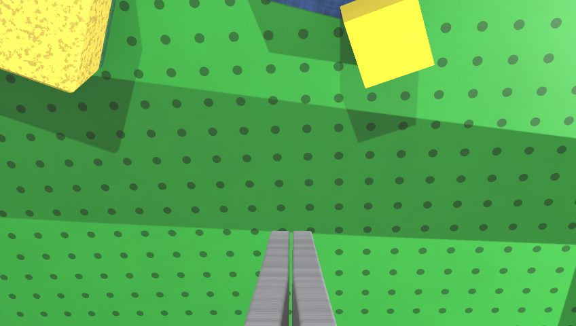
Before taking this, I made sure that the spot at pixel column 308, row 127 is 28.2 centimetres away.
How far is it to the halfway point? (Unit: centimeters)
14.1 centimetres
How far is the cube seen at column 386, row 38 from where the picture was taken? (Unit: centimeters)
22.2 centimetres
